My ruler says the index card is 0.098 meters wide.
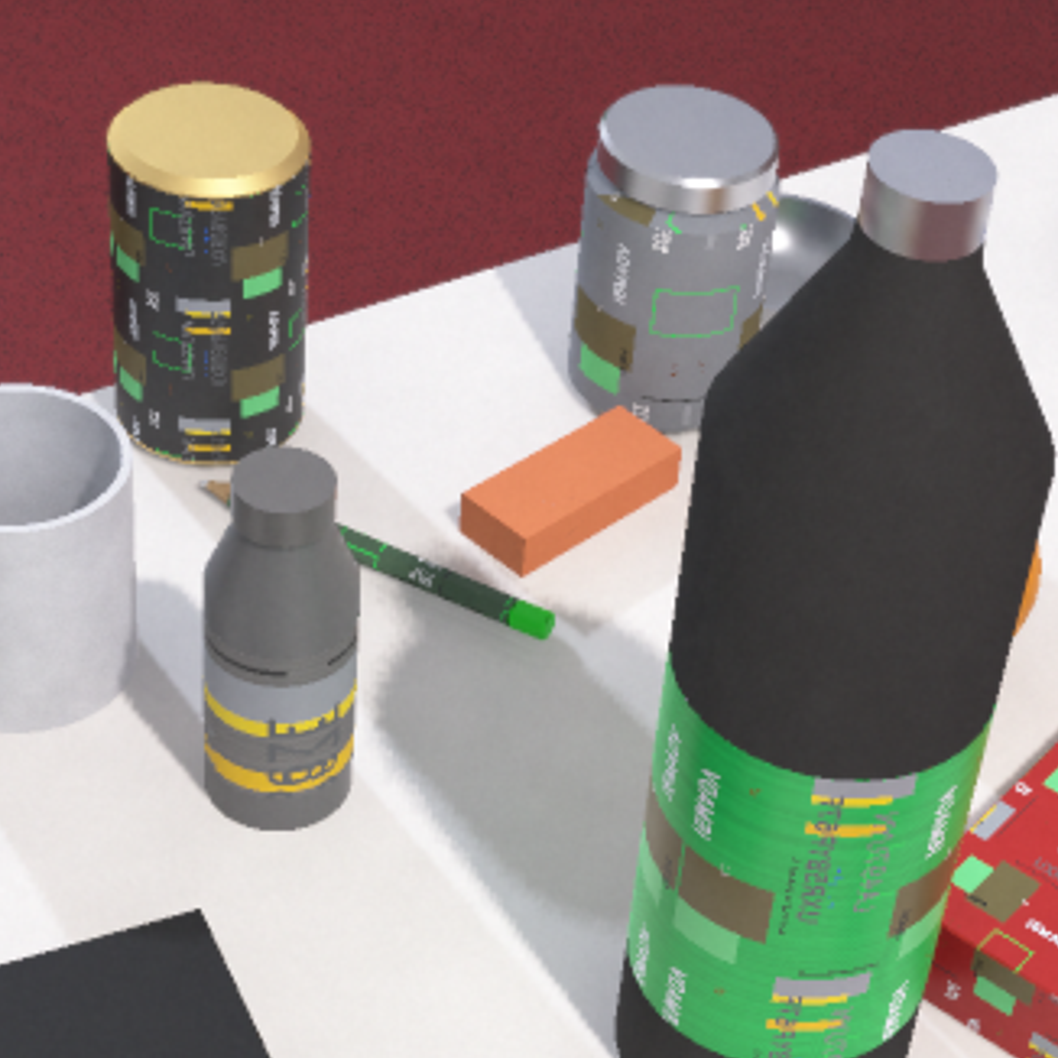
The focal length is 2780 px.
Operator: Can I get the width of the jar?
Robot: 0.068 meters
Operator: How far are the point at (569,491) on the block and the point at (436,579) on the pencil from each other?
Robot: 0.06 meters
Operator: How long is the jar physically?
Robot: 0.123 meters
